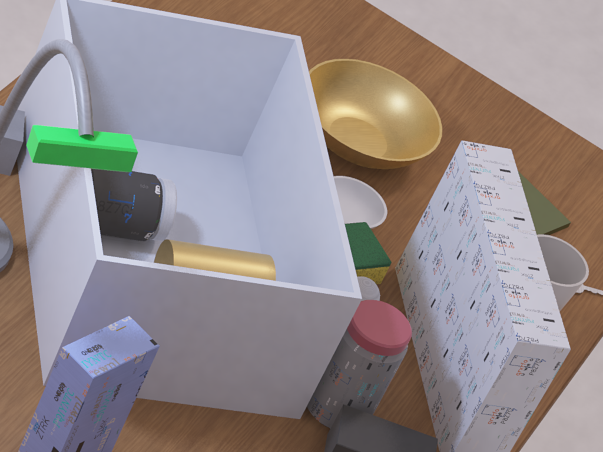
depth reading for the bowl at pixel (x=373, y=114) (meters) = 3.07
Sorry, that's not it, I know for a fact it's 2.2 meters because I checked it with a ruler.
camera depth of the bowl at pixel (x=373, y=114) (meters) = 2.2
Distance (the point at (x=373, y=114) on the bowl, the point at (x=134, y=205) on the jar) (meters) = 0.31
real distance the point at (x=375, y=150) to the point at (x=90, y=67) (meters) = 0.26
